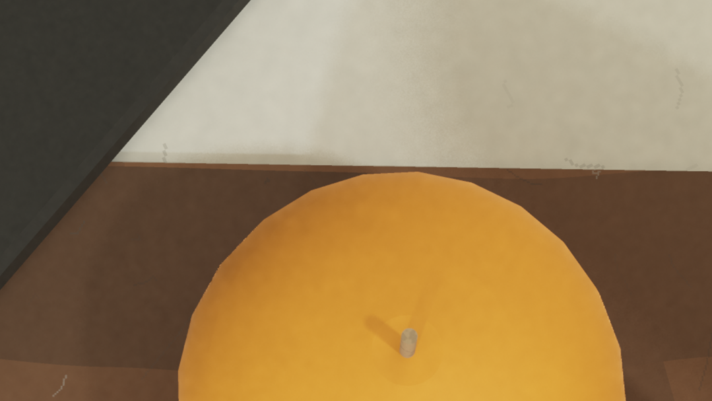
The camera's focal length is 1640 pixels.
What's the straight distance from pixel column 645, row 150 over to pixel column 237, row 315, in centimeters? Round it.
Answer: ~12 cm.
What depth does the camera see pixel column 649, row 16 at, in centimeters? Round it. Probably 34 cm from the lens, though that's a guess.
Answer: ~36 cm.
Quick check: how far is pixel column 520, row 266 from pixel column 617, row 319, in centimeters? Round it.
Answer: ~7 cm.
